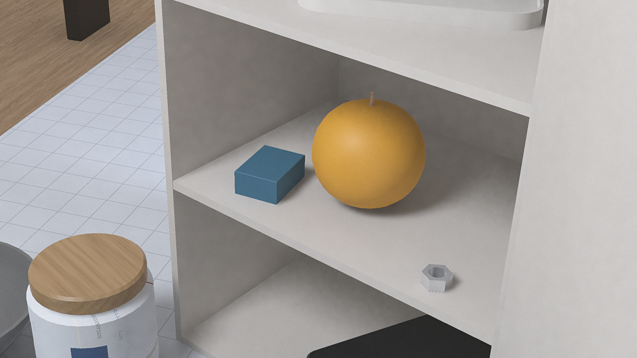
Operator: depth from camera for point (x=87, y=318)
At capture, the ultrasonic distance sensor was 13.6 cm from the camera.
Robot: 59.6 cm
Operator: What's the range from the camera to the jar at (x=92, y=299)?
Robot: 59 cm
